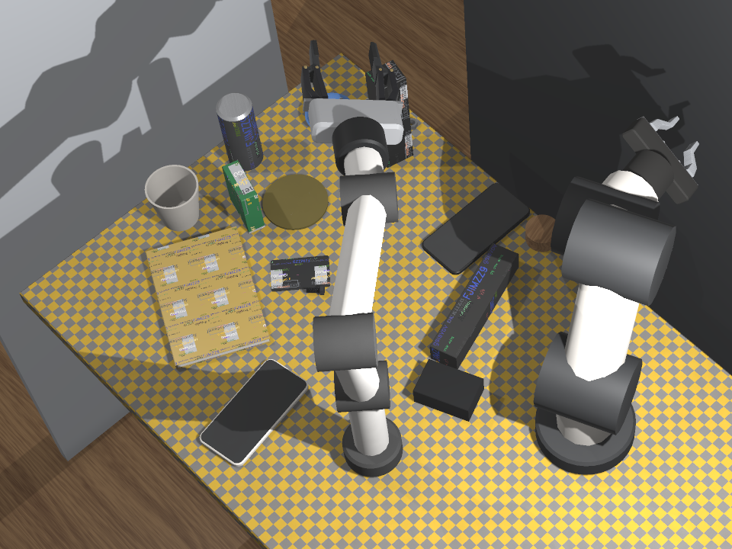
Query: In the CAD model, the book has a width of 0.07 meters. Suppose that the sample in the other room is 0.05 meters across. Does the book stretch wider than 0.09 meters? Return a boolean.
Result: false
